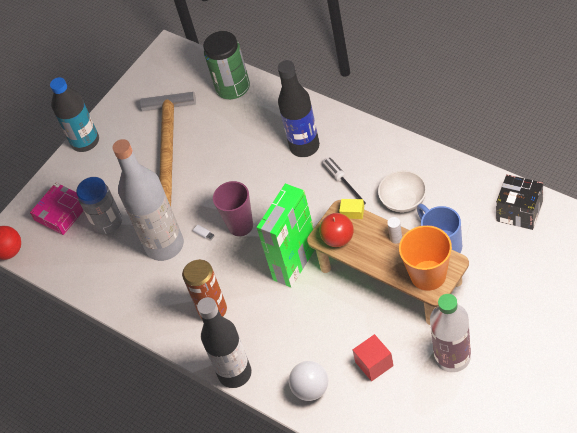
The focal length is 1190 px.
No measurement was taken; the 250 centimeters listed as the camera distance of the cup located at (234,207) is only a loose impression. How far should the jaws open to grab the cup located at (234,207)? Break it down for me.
Distance ~ 215.5 cm
Opposite edges: (218, 211), (250, 206)
Span in pixels = sqrt((250 - 218)**2 + (211 - 206)**2) = 32 px
True span = distance * span in pixels / focal length = 215.5 * 32 / 1190 = 5.8 cm
